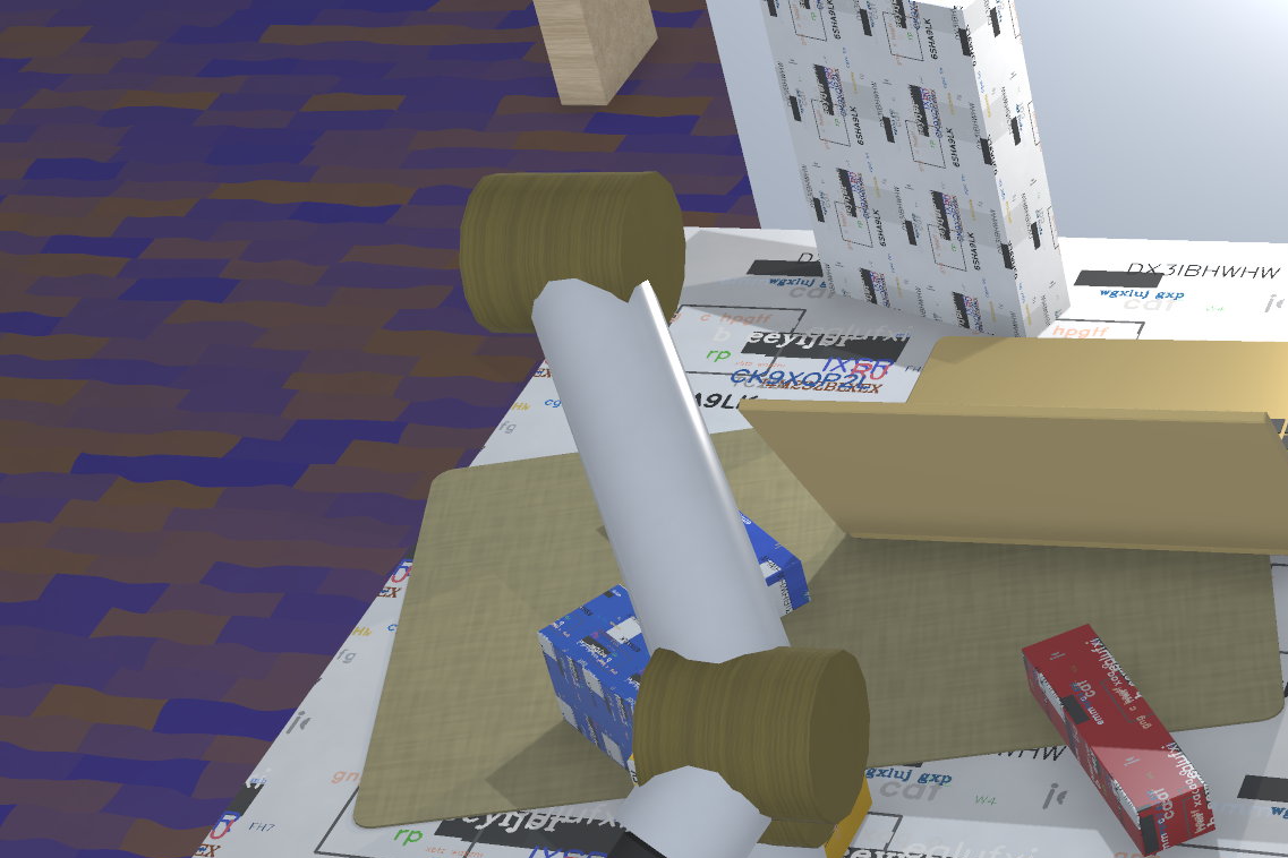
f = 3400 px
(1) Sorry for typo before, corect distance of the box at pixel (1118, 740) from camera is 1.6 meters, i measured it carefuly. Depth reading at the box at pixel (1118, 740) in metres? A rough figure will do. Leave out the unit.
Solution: 1.6
